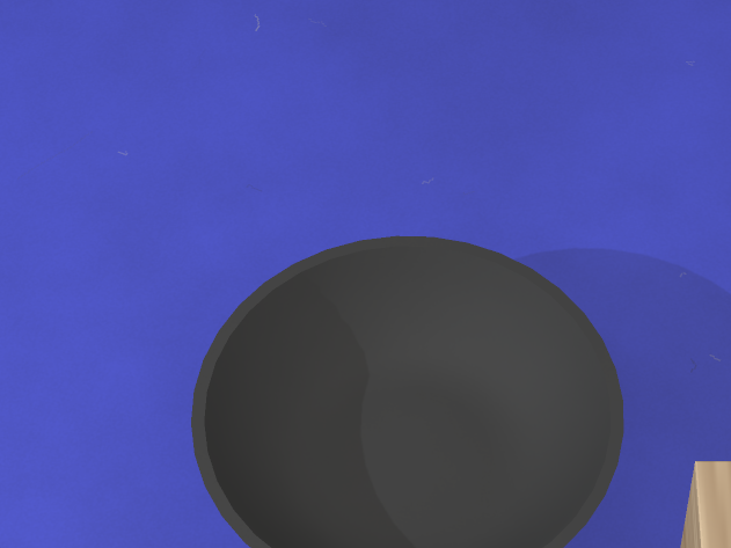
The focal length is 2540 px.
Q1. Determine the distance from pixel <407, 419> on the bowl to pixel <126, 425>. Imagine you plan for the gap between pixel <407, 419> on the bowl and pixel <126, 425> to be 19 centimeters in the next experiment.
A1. 6.7 centimeters

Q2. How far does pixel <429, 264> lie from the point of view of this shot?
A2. 60.5 centimeters

